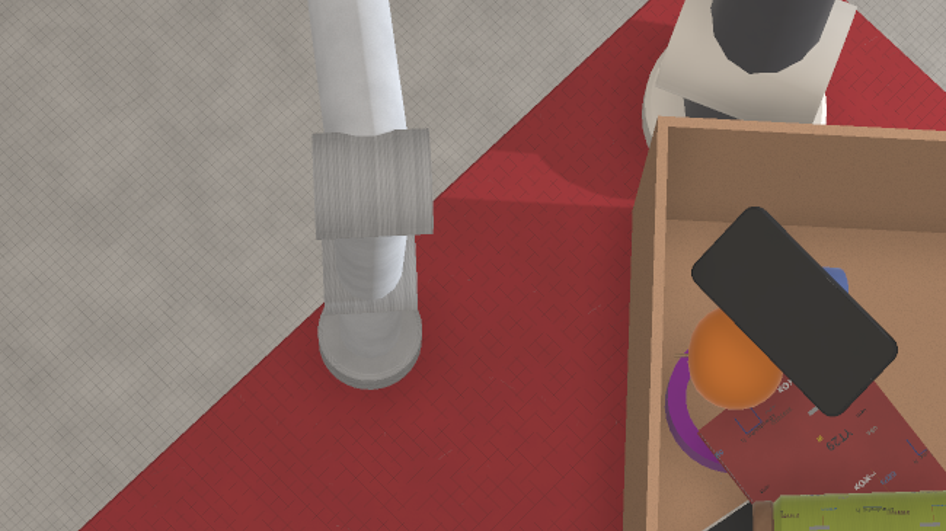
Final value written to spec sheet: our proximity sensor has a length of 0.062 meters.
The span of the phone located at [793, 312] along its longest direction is 0.15 meters.
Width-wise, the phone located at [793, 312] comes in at 0.07 meters.
